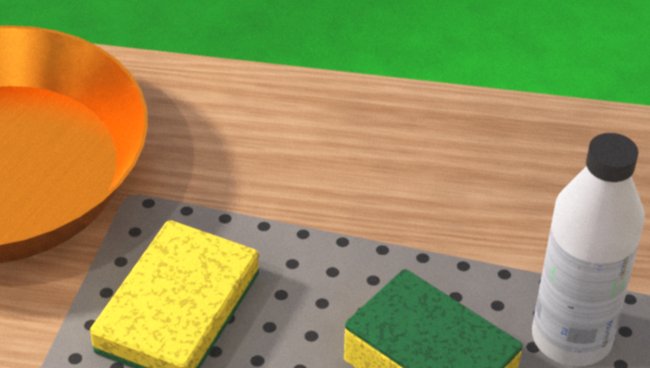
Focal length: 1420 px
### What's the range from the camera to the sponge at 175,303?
0.973 m.

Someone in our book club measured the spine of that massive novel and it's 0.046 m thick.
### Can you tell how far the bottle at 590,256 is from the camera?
0.891 m.

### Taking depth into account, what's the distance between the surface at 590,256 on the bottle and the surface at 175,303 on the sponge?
0.284 m.

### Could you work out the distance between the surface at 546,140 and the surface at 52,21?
1.446 m.

